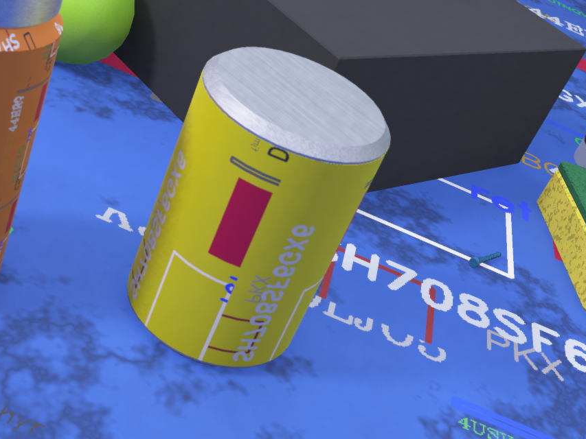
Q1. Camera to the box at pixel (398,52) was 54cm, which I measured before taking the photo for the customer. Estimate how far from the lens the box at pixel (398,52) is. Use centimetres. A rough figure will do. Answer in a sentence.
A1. The distance between the lens and the box at pixel (398,52) is 54cm.

